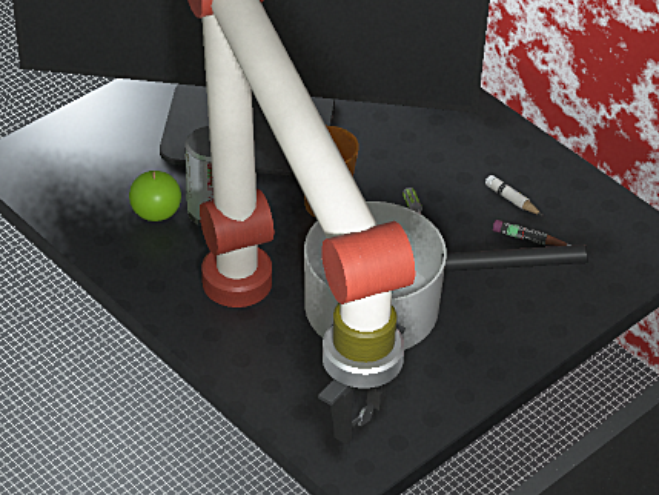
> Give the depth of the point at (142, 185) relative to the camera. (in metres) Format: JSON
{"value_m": 2.37}
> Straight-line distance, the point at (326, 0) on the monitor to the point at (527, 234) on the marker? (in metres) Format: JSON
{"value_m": 0.39}
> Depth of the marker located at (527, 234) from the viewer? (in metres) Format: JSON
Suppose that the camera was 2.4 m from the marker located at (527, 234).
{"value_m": 2.4}
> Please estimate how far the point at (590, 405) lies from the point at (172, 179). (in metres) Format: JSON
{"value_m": 1.02}
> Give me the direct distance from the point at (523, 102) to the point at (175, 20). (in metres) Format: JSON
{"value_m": 0.86}
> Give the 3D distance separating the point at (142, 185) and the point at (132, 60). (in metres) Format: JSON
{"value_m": 0.2}
